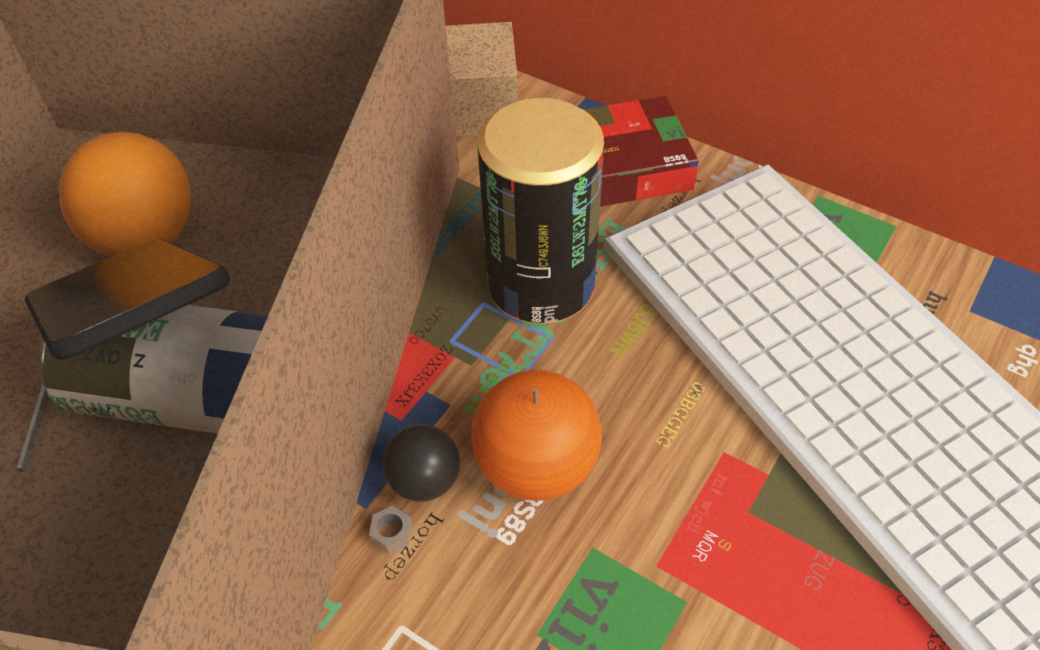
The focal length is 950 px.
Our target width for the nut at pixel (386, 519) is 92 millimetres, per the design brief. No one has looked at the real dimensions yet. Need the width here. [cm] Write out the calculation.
Distance ≈ 47.8 cm
Opposite edges: (370, 538), (410, 521)
Apparent size = sqrt((410 - 370)^2 + (538 - 521)^2) = 43 px
True size = distance * apparent size / focal length = 47.8 * 43 / 950 = 2.2 cm
